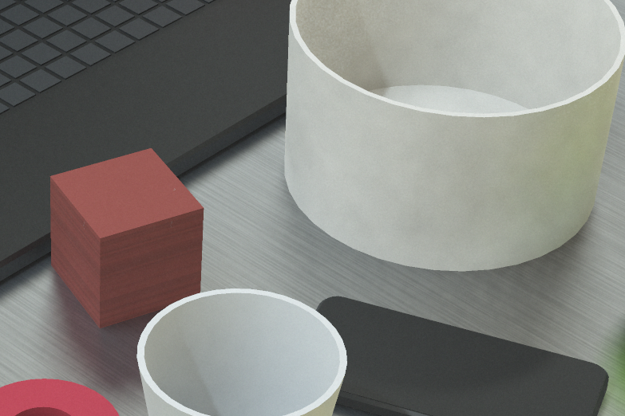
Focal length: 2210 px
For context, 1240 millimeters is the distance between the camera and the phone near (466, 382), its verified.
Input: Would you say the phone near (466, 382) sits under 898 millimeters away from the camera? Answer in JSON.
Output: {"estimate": false}
